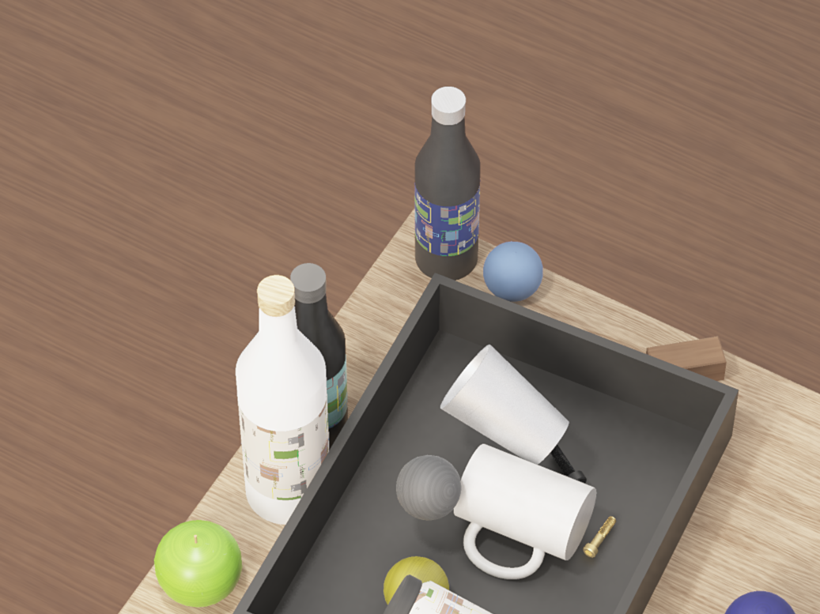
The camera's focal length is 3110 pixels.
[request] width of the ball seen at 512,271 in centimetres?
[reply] 5 cm.
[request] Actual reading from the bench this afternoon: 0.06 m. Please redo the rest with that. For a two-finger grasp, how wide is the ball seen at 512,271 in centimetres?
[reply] 6 cm.
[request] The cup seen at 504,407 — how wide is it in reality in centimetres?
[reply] 7 cm.
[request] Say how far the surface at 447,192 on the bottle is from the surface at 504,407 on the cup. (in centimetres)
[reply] 24 cm.
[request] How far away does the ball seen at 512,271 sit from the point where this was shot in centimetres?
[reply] 314 cm.
